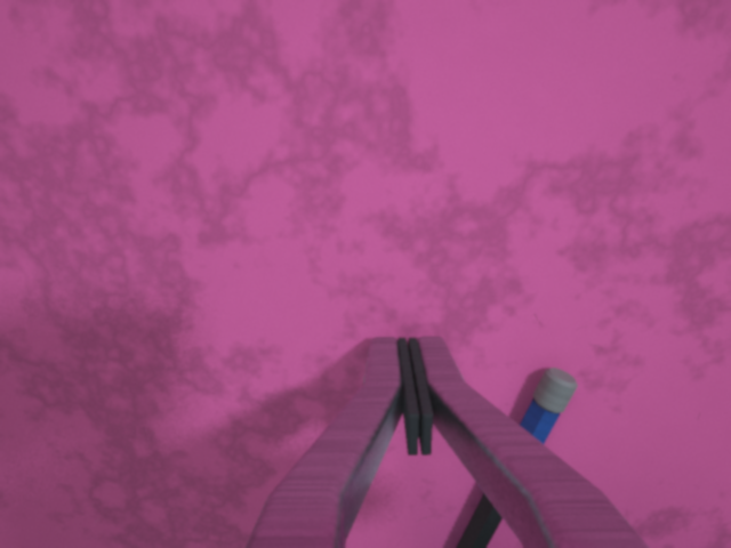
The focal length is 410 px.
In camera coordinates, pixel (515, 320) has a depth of 4.8 inches.
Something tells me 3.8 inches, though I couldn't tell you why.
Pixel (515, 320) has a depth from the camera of 4.8 inches.
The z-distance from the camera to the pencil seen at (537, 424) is 4.8 inches.
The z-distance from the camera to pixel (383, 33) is 3.8 inches.
